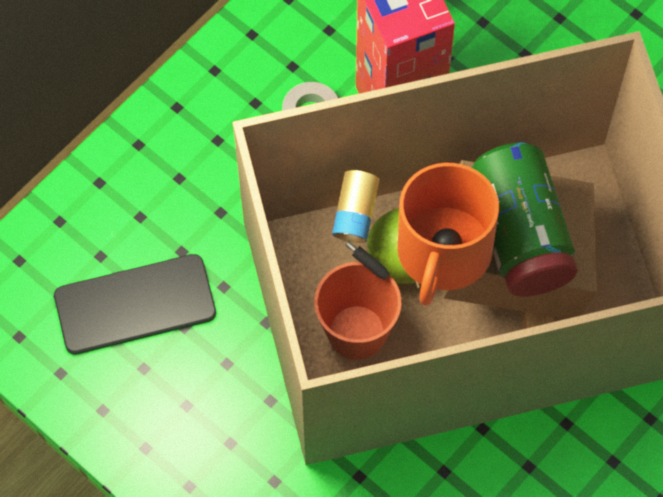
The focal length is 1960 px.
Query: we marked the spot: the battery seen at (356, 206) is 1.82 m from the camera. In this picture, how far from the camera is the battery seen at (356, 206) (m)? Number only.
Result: 1.82
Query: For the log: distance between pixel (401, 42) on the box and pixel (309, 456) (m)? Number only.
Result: 0.39
